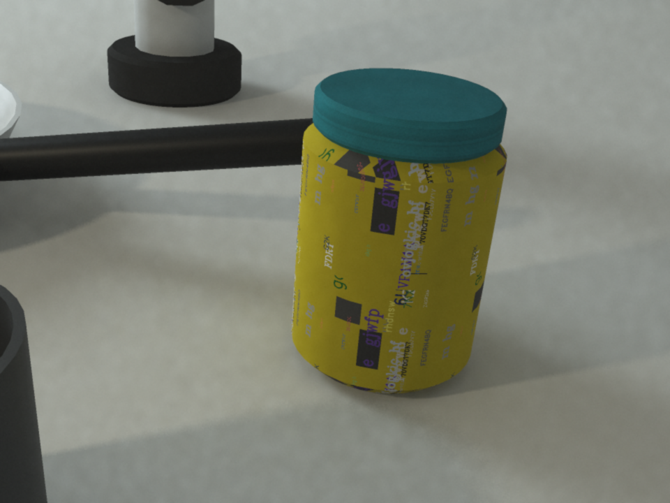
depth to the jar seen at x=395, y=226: 28 centimeters
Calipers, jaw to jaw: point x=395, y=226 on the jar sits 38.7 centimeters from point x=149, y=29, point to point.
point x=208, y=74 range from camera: 58.6 centimeters
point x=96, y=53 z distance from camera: 70.9 centimeters
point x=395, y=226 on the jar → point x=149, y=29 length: 38.7 centimeters
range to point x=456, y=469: 27 centimeters
